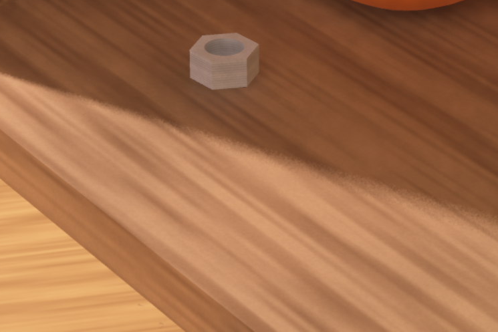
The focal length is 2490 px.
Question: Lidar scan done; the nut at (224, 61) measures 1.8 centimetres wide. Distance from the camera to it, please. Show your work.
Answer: Physical size = 1.8 cm (from the question)
Opposite edges: (190, 62), (258, 60)
Size in the image = √((258 − 190)² + (62 − 60)²) = 68 px
Distance = focal length × physical size ÷ size in the image = 2490 × 1.8 ÷ 68 = 65.9 cm
